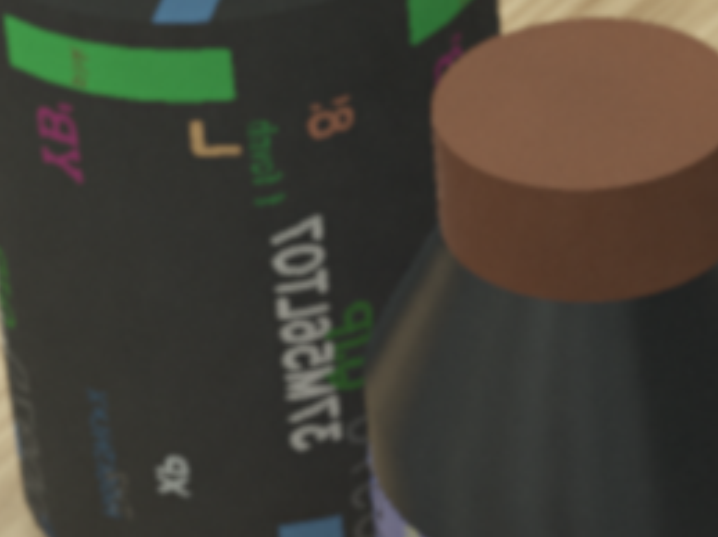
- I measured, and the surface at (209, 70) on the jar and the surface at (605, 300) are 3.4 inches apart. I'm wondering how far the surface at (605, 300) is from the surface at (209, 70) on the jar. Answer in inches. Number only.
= 3.4
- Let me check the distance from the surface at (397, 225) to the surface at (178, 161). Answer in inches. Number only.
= 1.4
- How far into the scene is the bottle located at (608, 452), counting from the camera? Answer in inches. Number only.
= 21.7
